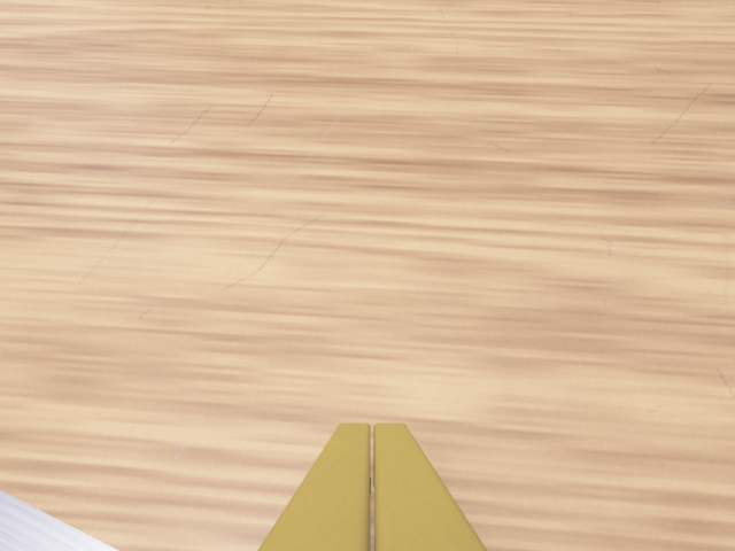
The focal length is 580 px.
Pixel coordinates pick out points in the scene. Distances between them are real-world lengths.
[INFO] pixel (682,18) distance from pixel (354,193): 130 mm.
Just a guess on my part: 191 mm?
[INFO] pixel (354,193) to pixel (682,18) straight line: 130 mm.
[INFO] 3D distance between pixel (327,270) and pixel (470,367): 43 mm.
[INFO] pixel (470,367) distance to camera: 131 mm.
